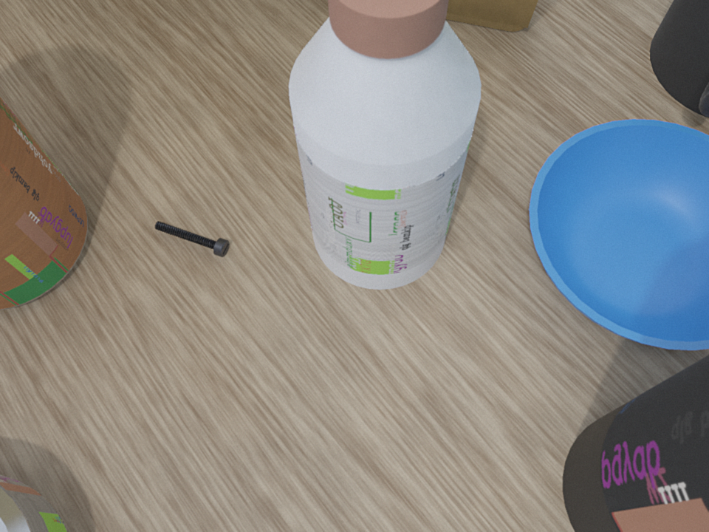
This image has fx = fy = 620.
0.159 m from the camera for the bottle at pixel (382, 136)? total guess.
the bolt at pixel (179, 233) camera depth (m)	0.26
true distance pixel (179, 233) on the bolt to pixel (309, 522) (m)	0.125
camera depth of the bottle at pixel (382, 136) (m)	0.168
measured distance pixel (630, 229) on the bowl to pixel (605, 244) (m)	0.013
